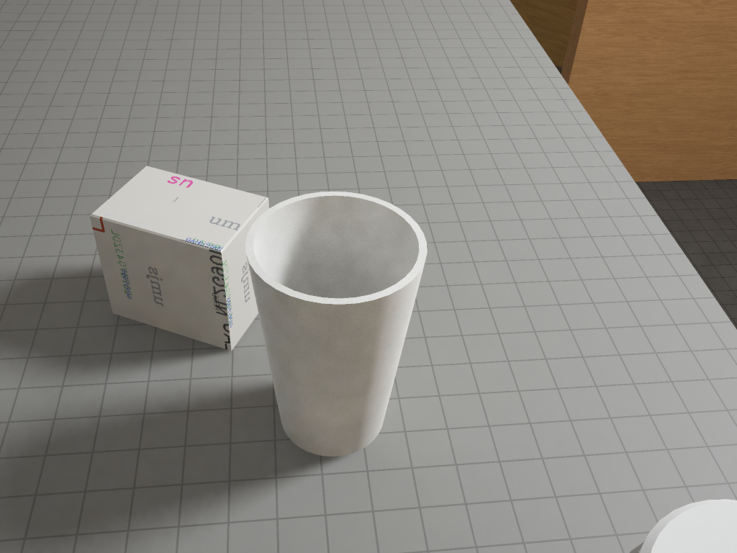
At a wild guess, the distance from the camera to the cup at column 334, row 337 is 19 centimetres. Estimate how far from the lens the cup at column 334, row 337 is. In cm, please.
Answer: 27.1 centimetres
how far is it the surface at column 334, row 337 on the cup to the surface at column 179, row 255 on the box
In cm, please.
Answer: 11 centimetres
